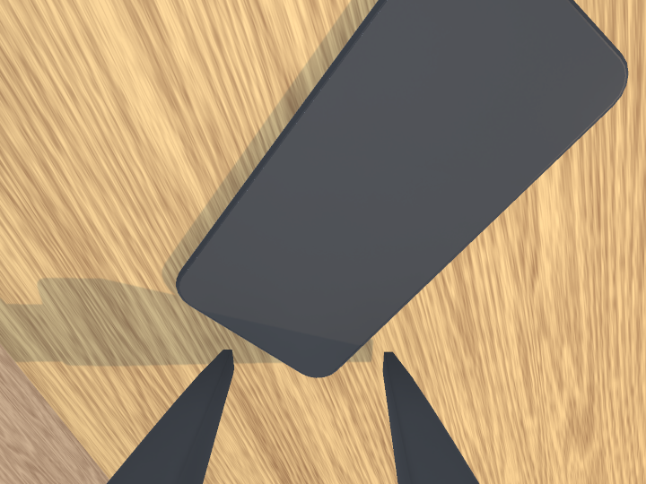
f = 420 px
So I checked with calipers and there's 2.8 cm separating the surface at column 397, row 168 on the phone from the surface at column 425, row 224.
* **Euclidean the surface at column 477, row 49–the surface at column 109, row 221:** 17.1 cm
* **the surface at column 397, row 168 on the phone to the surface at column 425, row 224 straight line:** 2.8 cm
